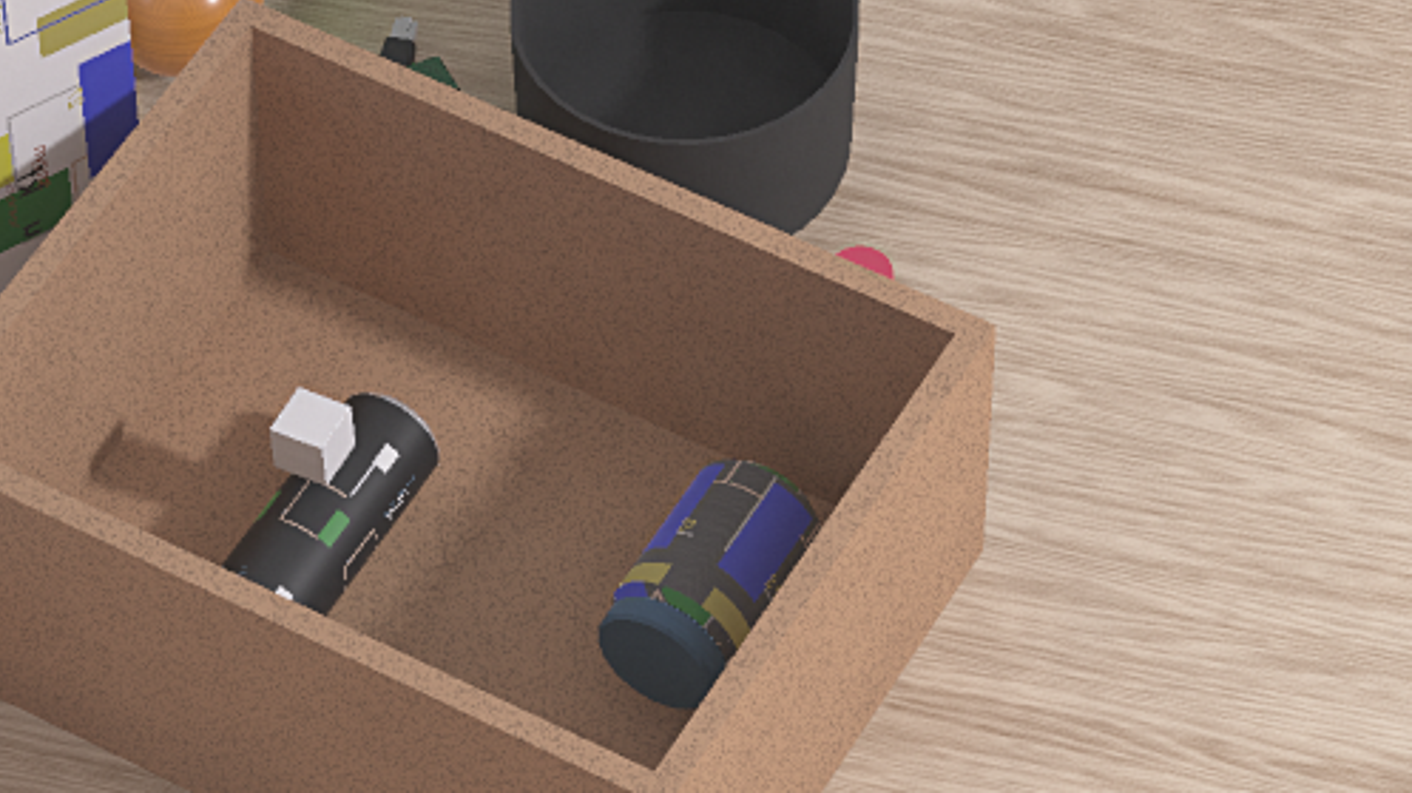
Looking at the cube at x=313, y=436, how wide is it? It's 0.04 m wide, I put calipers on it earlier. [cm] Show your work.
Actual size = 4.0 cm (as stated)
So the width is 4.0 cm.
